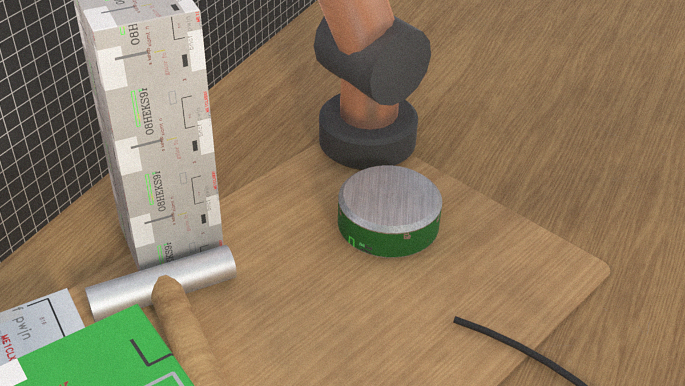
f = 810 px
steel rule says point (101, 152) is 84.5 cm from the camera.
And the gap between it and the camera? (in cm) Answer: 84.5
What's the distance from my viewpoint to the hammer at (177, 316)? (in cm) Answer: 43.6
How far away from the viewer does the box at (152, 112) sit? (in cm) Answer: 41.7
